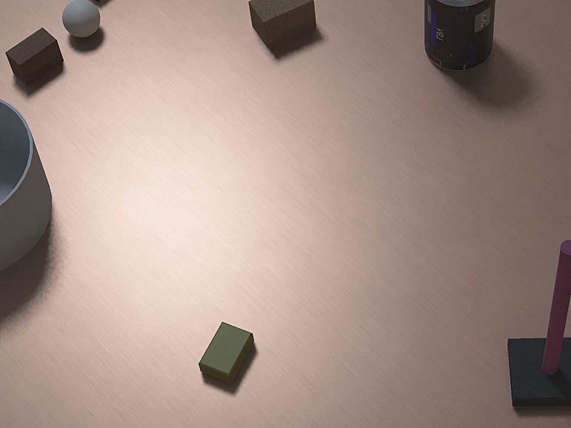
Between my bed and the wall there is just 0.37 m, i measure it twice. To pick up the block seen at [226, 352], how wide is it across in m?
About 0.04 m.
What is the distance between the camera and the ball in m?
Maybe 1.5 m.
